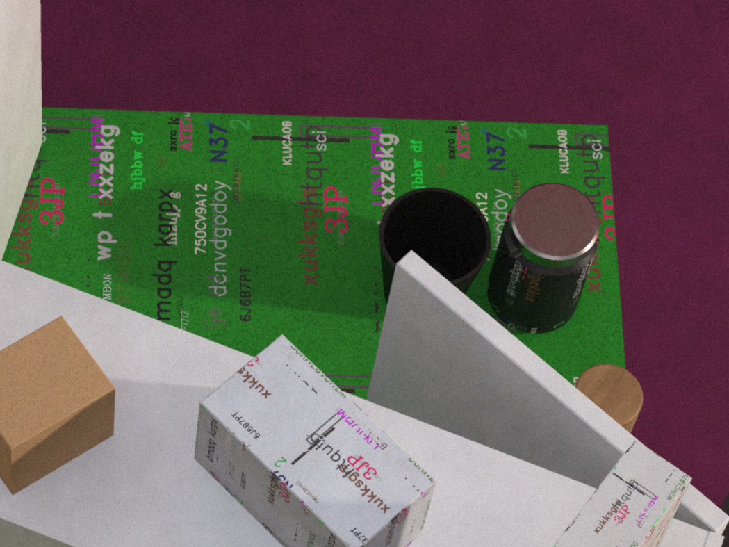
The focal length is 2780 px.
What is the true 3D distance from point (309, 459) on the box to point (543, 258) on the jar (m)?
approximately 0.44 m
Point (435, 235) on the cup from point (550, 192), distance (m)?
approximately 0.11 m
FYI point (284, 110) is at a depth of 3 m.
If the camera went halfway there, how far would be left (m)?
1.5 m
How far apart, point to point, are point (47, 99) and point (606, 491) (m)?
approximately 1.62 m
